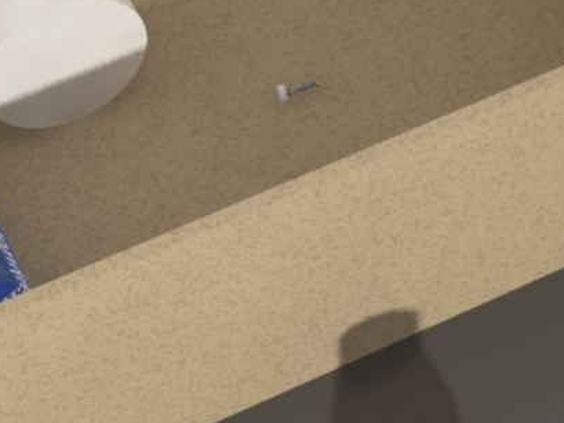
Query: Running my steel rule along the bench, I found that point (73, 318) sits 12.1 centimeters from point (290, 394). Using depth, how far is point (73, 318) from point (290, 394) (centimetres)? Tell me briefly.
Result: It's 12.1 centimeters, as stated.
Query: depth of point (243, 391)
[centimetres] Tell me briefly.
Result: That's 85.4 centimeters.
